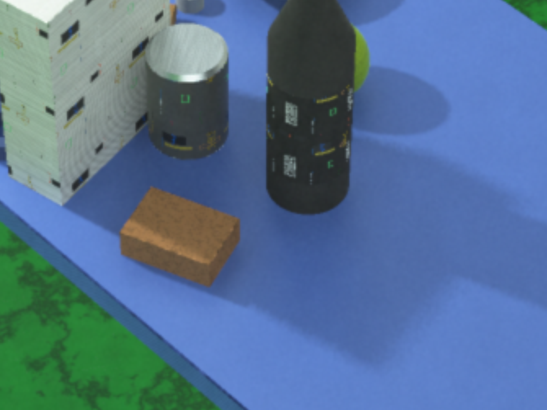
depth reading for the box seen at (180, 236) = 216 centimeters
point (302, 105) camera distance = 211 centimeters
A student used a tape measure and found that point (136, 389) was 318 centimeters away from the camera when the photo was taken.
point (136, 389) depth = 318 centimeters
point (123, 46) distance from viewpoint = 218 centimeters
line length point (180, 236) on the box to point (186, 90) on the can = 13 centimeters
